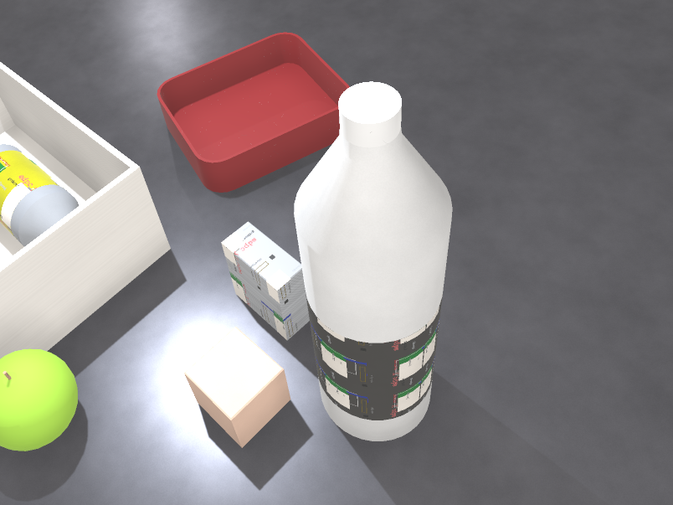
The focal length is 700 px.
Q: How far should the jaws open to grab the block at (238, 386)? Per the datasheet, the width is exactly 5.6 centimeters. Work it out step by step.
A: Actual span = 5.6 cm (given)
There's nothing to calculate: the width is 5.6 cm.
